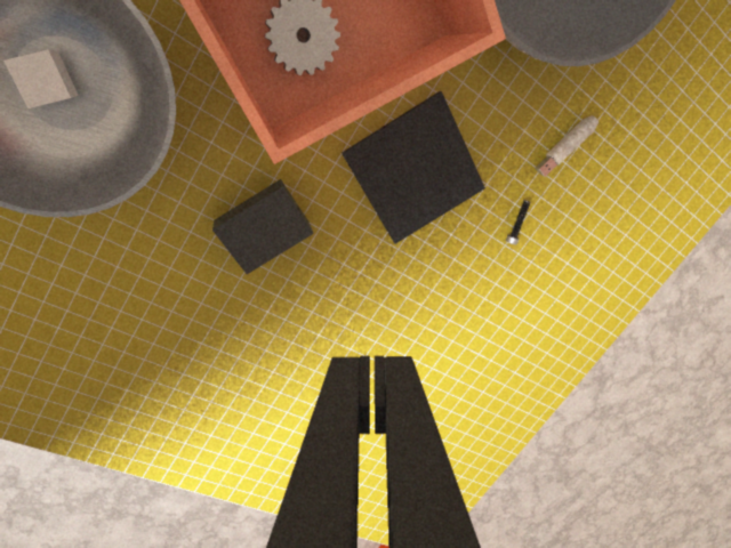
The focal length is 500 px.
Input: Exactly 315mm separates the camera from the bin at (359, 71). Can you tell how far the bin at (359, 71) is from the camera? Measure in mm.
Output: 315mm
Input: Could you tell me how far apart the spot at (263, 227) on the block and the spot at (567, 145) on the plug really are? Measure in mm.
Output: 221mm
